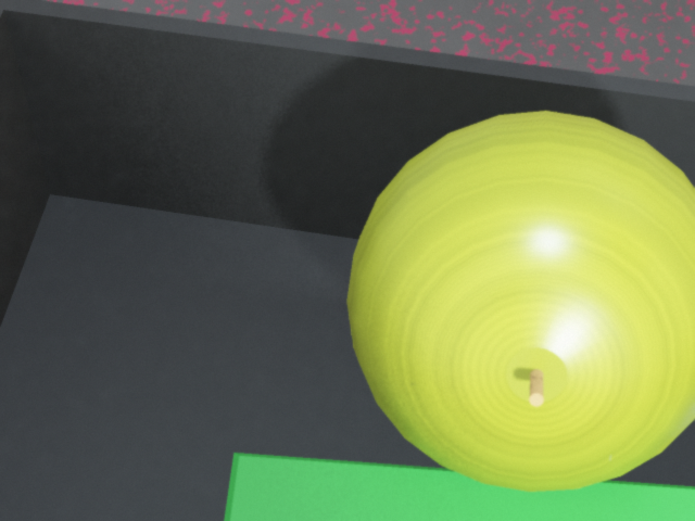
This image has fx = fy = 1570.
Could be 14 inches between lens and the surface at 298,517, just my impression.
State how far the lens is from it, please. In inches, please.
about 12.4 inches
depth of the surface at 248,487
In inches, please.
about 12.5 inches
